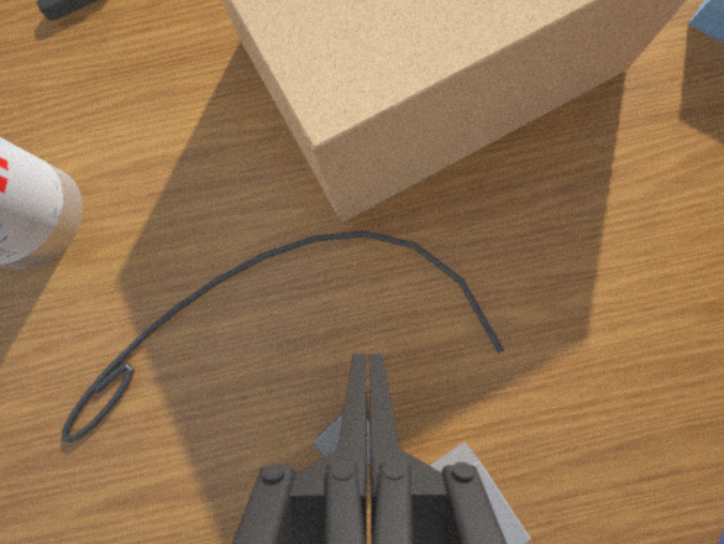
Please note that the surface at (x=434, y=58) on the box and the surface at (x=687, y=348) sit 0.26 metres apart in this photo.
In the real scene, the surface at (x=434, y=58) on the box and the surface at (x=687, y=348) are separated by 0.26 metres, point to point.
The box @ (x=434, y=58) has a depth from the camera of 0.198 metres.
